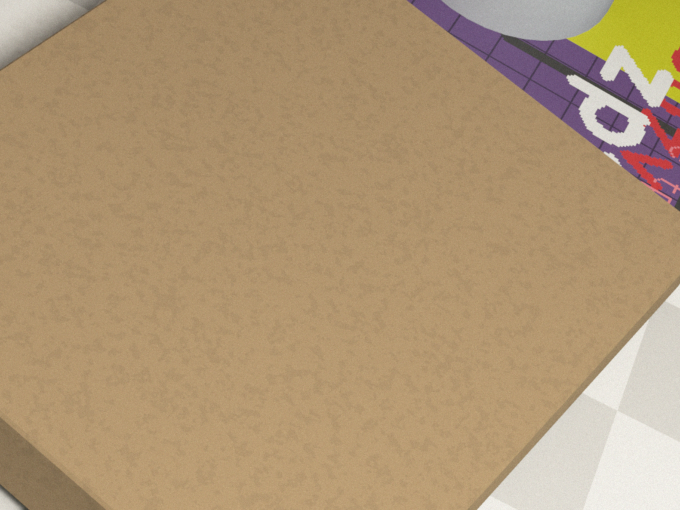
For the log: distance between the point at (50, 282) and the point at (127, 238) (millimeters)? 24
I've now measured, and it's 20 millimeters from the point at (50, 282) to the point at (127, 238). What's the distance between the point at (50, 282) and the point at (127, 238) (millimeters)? 20
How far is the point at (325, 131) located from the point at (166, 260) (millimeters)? 54
